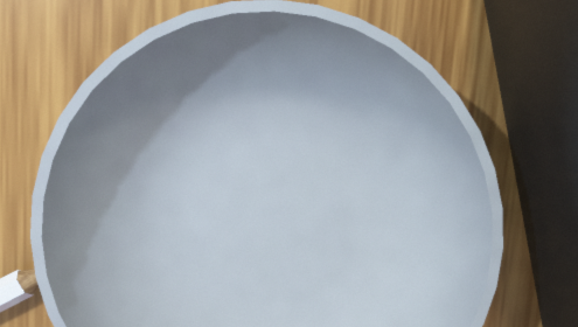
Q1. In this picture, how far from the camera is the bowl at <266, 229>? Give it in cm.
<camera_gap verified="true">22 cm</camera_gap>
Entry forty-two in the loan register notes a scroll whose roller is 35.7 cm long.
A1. 22 centimeters

